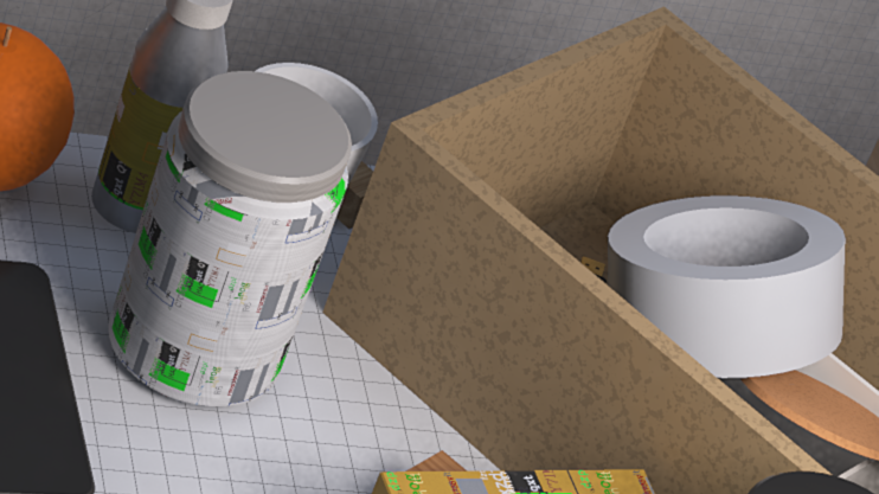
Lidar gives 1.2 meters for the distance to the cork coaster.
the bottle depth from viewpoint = 1.86 meters
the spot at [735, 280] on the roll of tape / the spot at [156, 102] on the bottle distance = 0.29 meters
